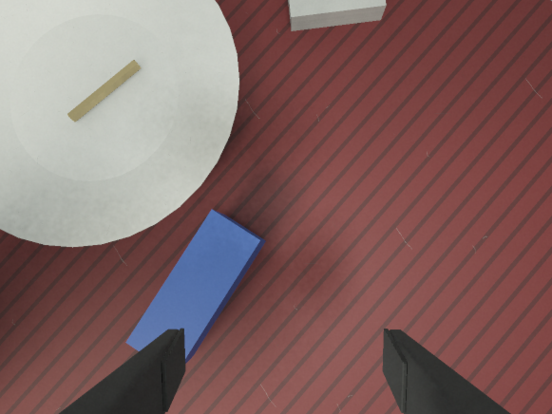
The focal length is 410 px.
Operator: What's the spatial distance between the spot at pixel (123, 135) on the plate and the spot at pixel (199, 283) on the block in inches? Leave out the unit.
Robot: 5.4
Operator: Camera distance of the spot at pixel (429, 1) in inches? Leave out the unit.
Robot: 12.5
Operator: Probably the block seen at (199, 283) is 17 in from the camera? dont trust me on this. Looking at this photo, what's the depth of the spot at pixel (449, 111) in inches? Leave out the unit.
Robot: 12.1
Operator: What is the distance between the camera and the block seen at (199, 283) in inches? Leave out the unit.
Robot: 10.2
